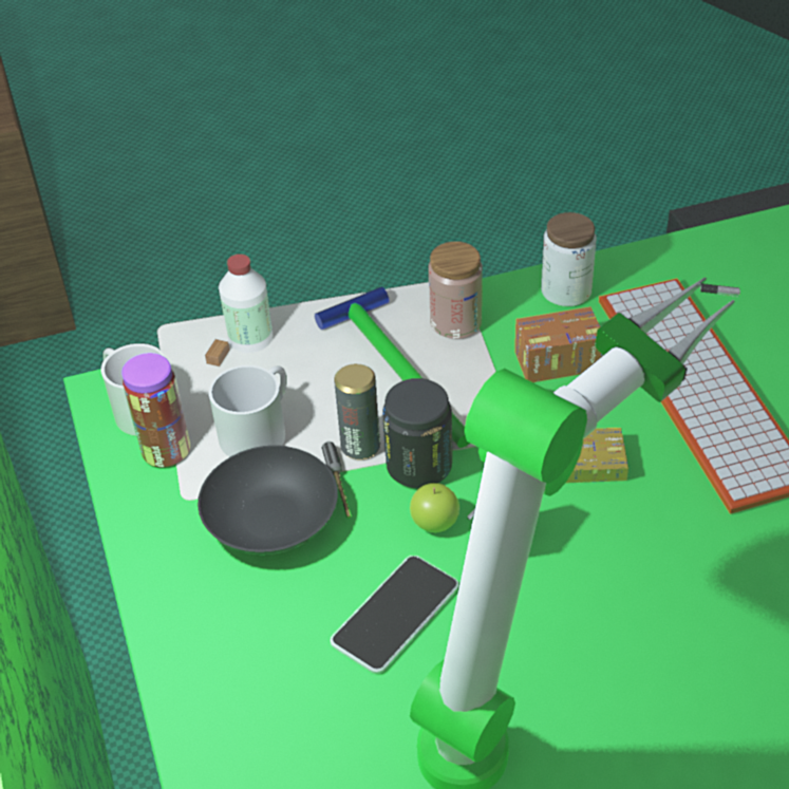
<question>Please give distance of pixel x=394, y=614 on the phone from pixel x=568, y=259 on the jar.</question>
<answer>around 60 cm</answer>
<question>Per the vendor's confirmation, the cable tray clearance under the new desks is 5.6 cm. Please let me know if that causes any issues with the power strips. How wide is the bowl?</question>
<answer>around 17 cm</answer>
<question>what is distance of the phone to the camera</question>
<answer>around 159 cm</answer>
